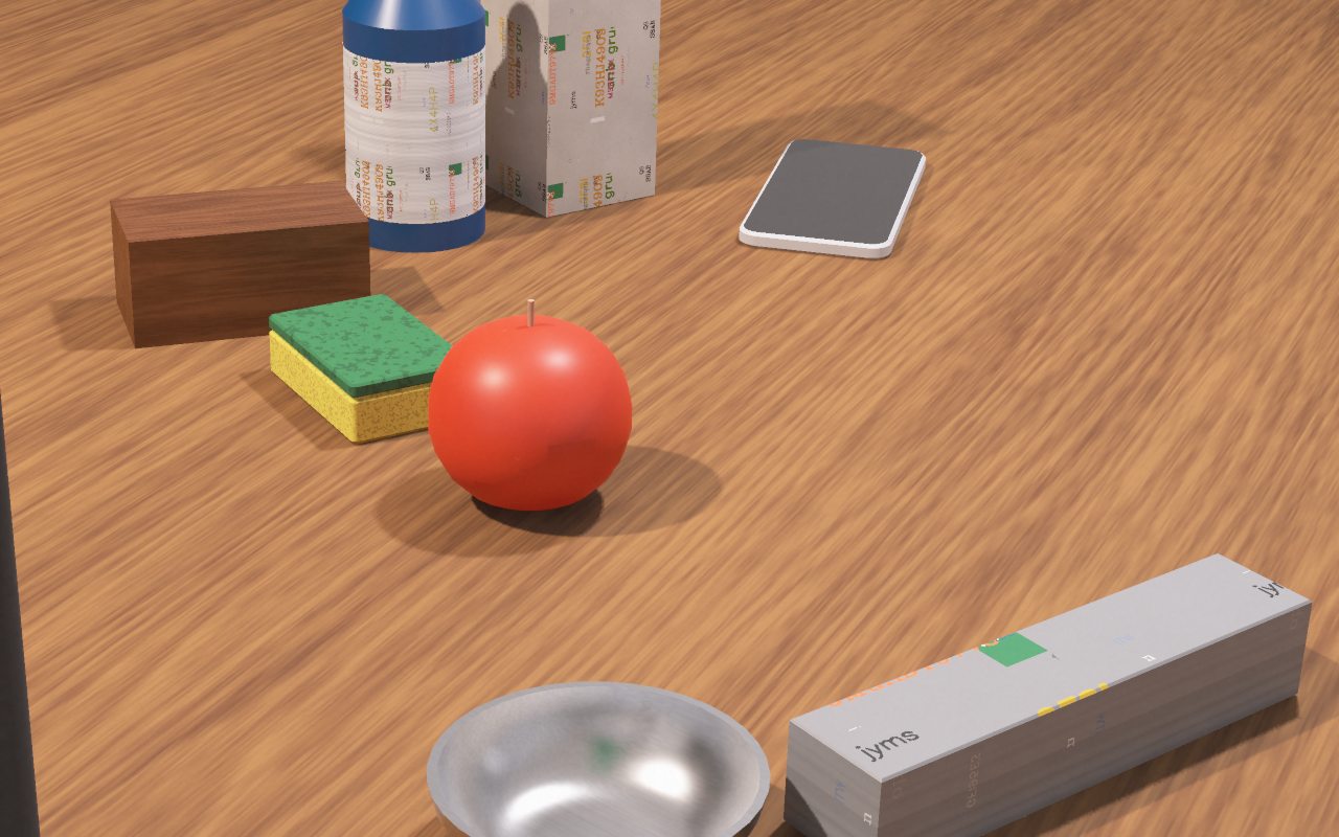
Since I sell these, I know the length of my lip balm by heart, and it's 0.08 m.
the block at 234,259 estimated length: 0.11 m.
